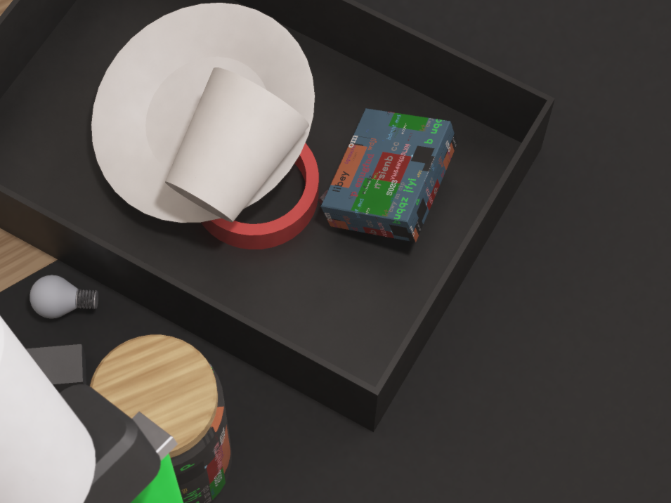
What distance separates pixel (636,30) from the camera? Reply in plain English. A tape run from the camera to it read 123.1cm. I'll go with the given 123.1cm.
